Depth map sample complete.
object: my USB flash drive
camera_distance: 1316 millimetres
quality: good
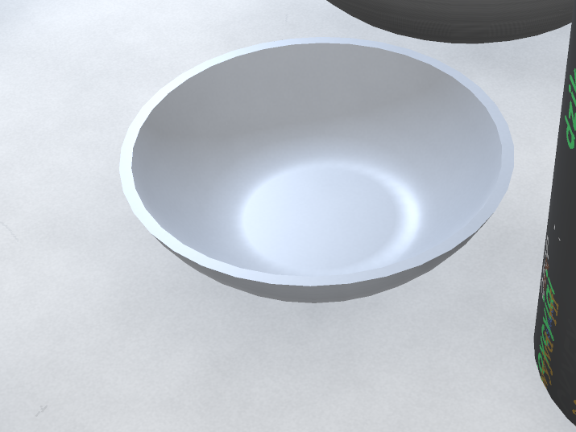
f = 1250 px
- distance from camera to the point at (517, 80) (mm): 375
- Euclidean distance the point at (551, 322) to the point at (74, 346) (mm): 114
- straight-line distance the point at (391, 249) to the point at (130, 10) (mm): 146
